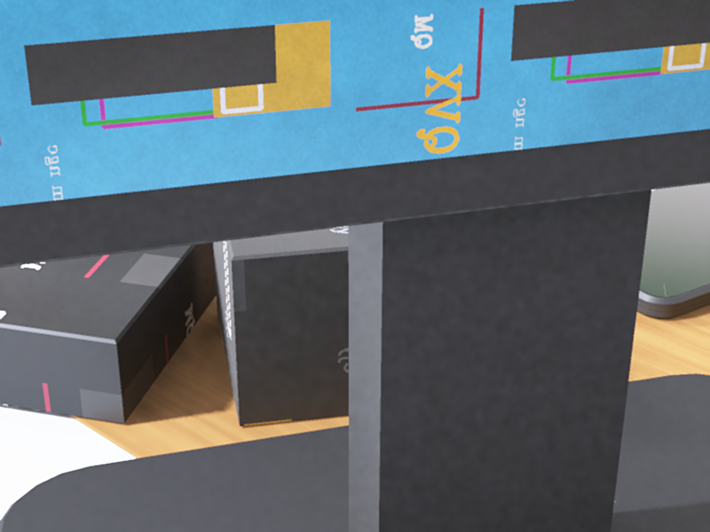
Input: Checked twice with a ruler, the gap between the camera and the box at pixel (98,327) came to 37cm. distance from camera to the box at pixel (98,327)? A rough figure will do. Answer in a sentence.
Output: That's 37cm.
